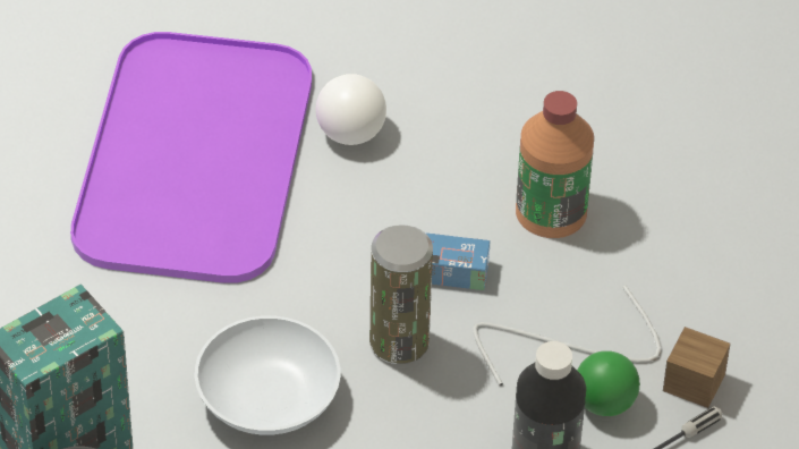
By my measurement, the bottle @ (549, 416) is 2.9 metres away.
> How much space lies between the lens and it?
2.9 metres
